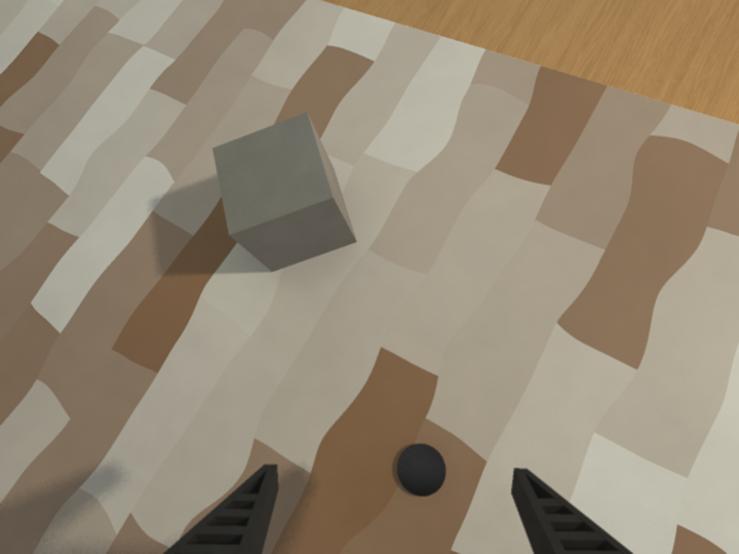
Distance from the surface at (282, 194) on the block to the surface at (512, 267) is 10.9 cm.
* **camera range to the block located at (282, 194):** 18.7 cm.
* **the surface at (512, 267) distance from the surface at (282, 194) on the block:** 10.9 cm.
